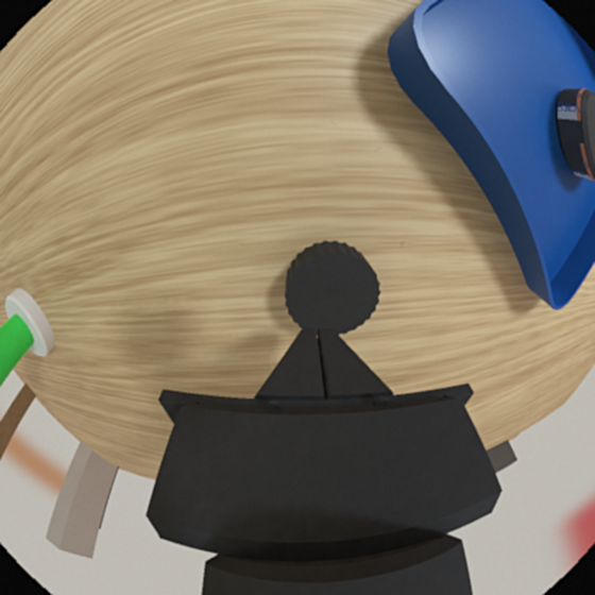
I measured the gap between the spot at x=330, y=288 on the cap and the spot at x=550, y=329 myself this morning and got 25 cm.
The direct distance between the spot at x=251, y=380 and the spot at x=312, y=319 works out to 7 cm.
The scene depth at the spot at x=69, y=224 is 9 cm.
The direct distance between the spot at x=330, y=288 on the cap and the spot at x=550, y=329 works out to 25 cm.
